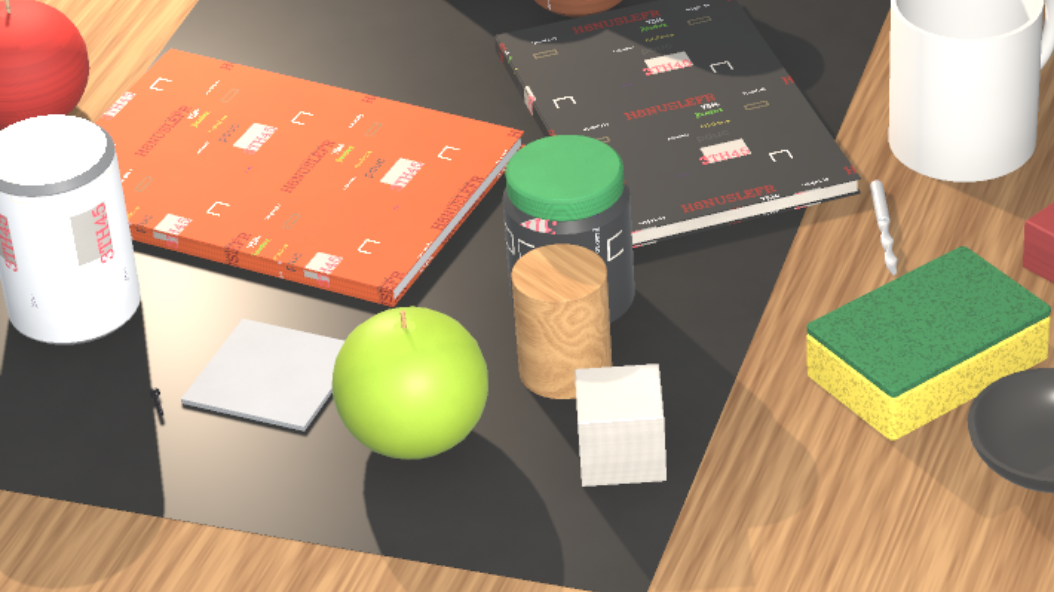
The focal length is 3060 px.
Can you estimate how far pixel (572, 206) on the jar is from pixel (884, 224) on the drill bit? 0.7 feet.
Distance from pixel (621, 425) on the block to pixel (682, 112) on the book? 1.1 feet.
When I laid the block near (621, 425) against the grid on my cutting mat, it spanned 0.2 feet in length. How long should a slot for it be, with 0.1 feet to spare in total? 0.3 feet.
